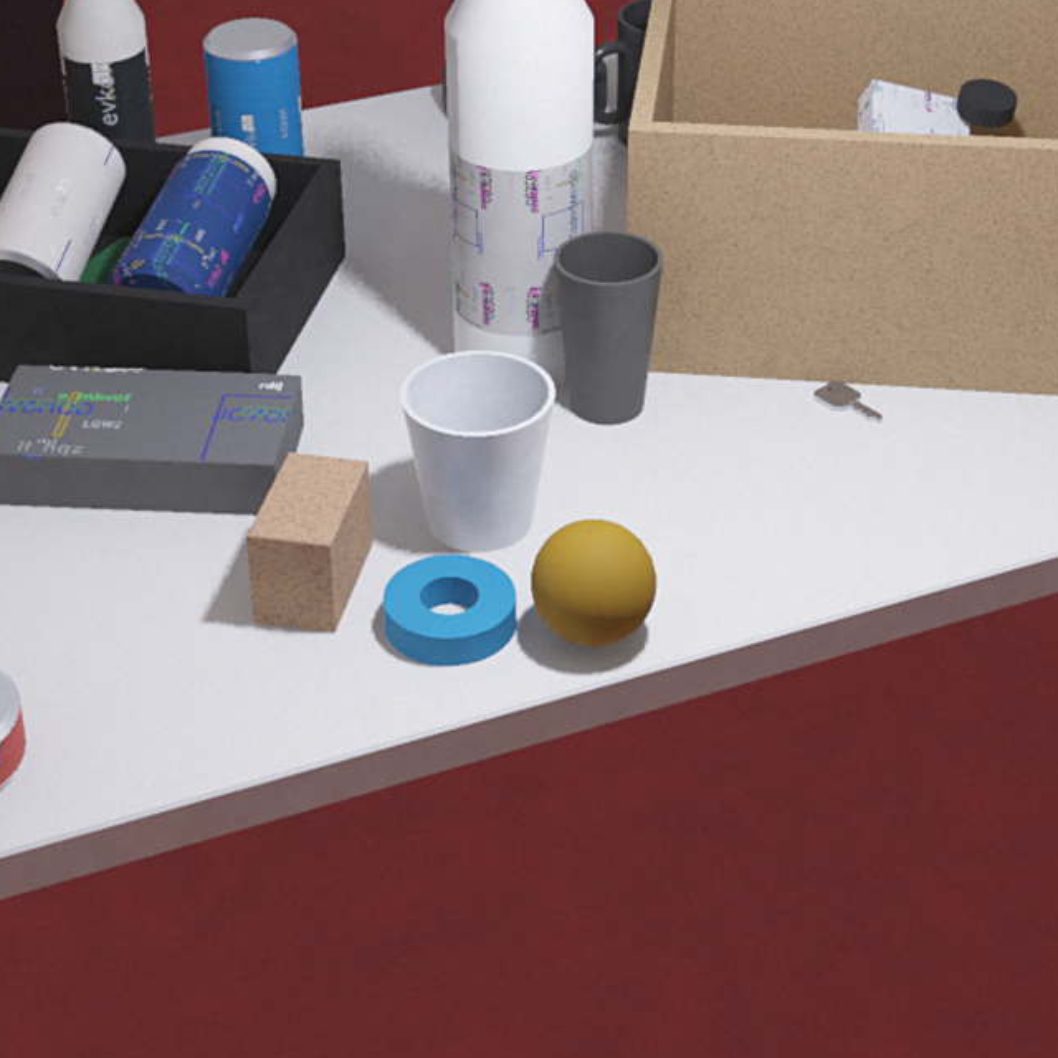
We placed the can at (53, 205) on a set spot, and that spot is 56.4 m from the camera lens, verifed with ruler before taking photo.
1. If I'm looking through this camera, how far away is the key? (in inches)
about 54.9 inches
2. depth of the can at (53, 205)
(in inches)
56.4 m can't be right. It looks like about 56.4 inches.
